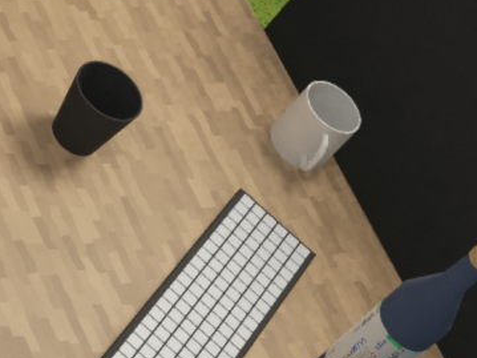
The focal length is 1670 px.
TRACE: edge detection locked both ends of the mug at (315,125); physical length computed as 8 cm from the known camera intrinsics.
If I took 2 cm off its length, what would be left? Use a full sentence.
That comes to 6 cm.
